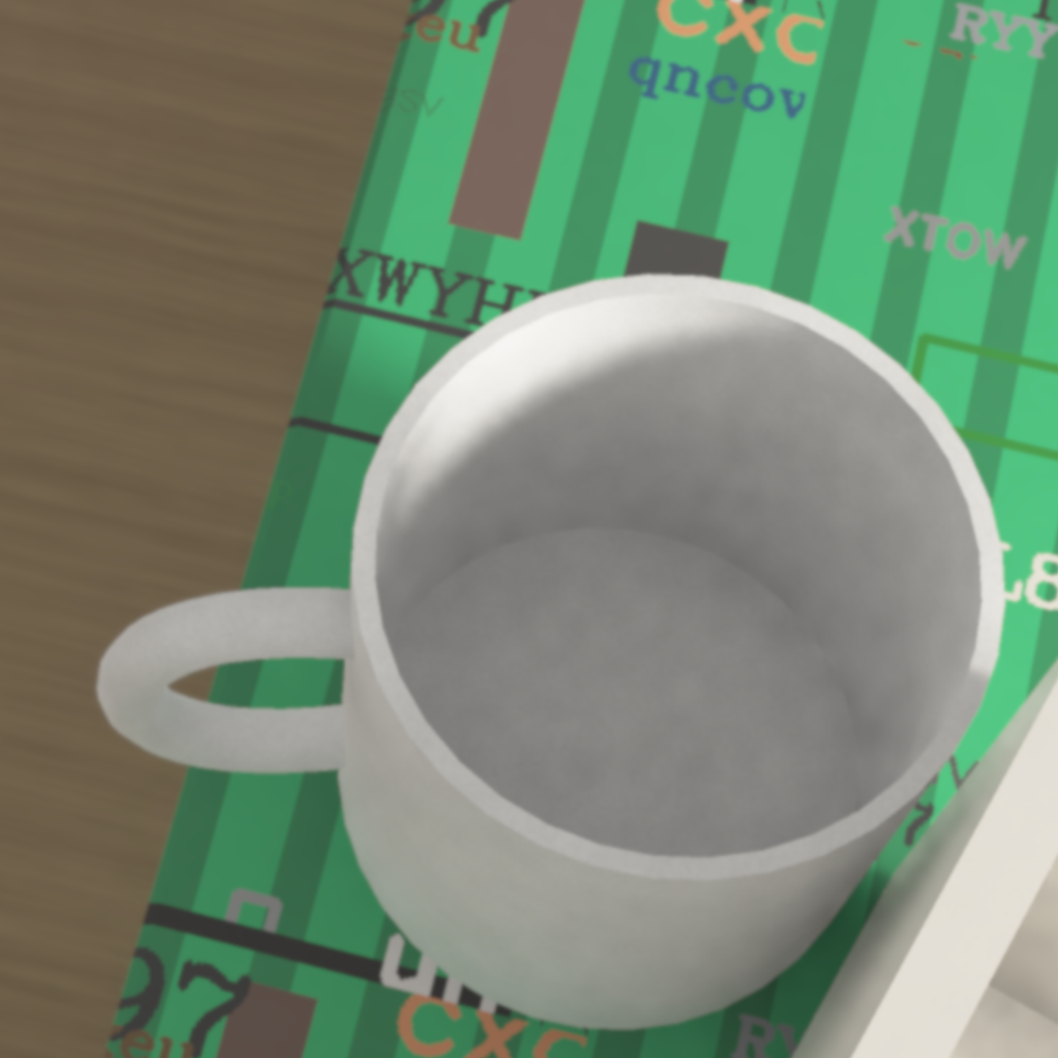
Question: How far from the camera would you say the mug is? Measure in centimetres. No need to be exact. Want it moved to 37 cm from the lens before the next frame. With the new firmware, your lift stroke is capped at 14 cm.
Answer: Approx. 47 cm.

